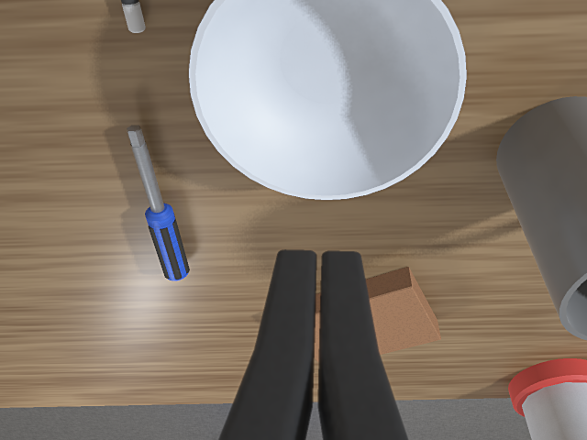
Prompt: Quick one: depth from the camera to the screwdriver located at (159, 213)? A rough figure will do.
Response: 32 centimeters

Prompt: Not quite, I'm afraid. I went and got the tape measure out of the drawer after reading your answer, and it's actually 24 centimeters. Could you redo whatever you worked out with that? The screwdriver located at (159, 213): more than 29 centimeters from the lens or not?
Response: No

